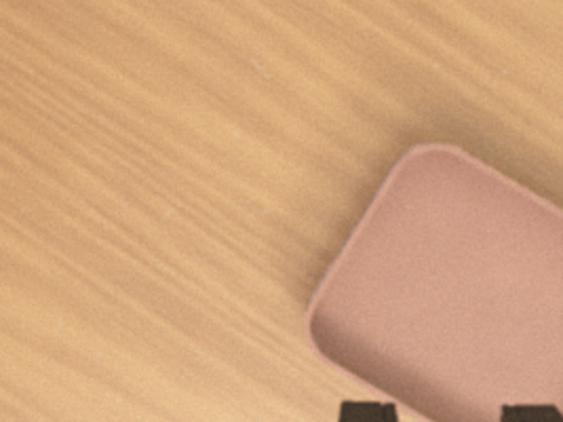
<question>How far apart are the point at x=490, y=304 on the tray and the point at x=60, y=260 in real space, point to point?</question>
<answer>5.7 inches</answer>
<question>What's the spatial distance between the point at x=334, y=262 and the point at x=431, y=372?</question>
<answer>2 inches</answer>
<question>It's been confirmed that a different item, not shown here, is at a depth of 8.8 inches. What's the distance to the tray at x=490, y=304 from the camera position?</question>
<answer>11.1 inches</answer>
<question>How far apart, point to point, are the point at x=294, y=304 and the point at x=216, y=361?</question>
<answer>1.3 inches</answer>
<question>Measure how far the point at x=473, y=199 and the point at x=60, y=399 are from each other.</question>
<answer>6.2 inches</answer>
